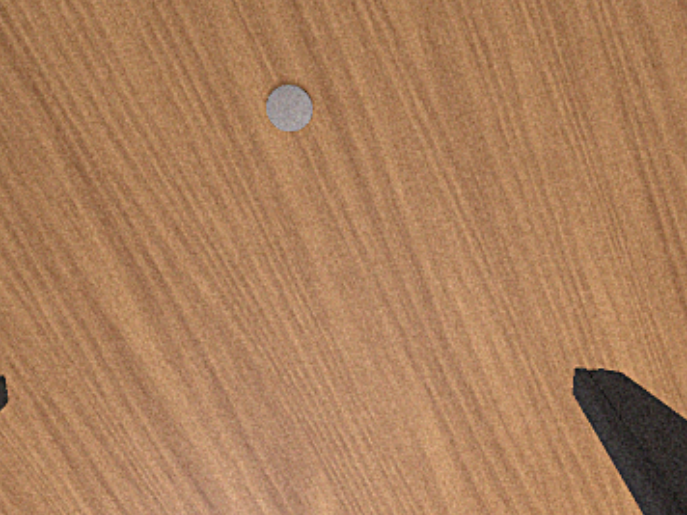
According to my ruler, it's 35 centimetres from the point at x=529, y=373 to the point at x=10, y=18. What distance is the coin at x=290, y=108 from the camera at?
about 37 centimetres

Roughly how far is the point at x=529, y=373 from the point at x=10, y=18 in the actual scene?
35 centimetres

